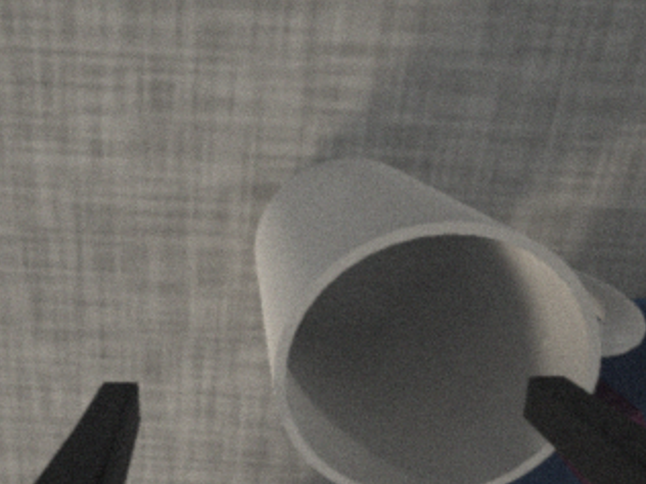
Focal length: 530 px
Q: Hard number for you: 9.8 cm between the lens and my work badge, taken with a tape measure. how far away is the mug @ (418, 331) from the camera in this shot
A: Seen from the camera, the mug @ (418, 331) lies at a depth of 23.3 cm.
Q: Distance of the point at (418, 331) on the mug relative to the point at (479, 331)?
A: The direct distance between the point at (418, 331) on the mug and the point at (479, 331) works out to 3.5 cm.
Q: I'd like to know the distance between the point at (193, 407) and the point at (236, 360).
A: The vector from the point at (193, 407) to the point at (236, 360) has a length of 3.5 cm.
